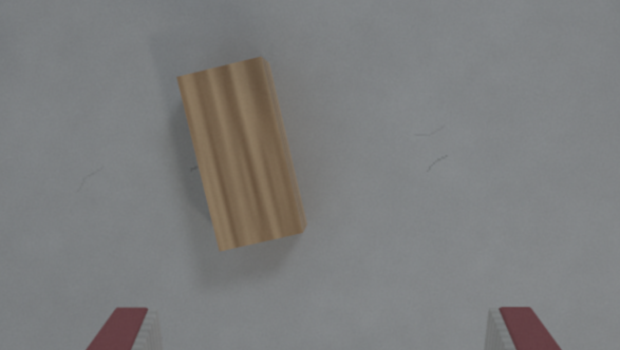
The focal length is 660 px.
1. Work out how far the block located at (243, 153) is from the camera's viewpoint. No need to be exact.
0.2 metres
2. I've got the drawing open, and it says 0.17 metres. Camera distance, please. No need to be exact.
0.17 metres
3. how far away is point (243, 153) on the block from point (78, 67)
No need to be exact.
0.06 metres
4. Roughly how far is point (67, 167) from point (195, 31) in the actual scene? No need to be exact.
0.05 metres
